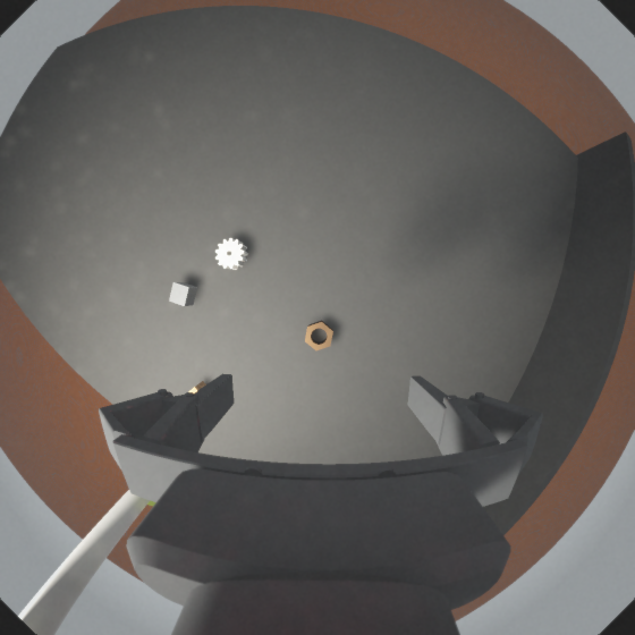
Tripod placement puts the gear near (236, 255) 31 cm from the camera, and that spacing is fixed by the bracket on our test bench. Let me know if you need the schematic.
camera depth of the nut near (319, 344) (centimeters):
33
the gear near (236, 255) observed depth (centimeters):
31
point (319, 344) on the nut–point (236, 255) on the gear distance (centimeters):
15
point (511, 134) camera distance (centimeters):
29
